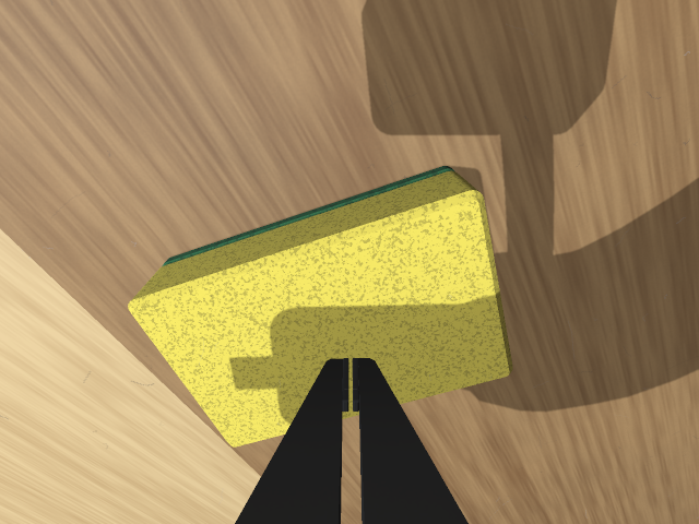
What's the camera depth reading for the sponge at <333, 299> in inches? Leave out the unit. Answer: 4.3
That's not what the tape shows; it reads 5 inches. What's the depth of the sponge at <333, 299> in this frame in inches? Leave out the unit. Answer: 5
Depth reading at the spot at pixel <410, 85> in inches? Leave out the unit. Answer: 5.1
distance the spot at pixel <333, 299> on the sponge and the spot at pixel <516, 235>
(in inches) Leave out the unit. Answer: 3.4
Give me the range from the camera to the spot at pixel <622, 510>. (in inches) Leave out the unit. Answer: 10.1
